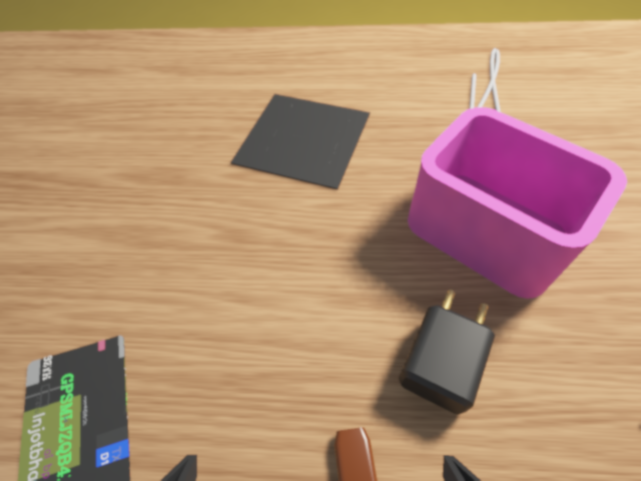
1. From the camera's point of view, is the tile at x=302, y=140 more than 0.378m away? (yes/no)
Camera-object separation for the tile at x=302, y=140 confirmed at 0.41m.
Yes.
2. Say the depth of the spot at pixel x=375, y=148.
0.403m.
